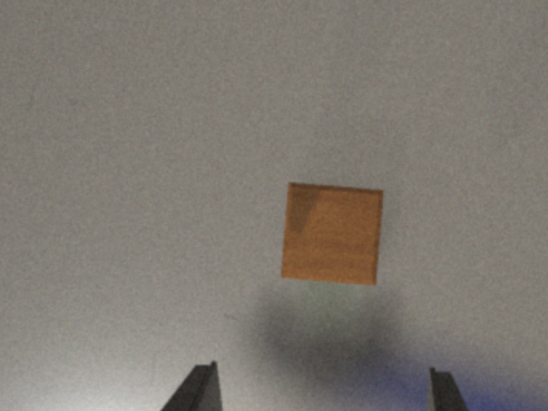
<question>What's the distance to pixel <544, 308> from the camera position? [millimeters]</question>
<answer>191 millimeters</answer>
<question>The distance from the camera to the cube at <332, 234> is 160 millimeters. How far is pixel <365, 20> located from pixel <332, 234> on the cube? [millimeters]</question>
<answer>69 millimeters</answer>
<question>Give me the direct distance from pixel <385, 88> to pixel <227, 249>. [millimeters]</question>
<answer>66 millimeters</answer>
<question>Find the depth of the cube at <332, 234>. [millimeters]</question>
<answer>160 millimeters</answer>
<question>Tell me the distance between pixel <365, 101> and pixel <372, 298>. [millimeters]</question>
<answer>58 millimeters</answer>
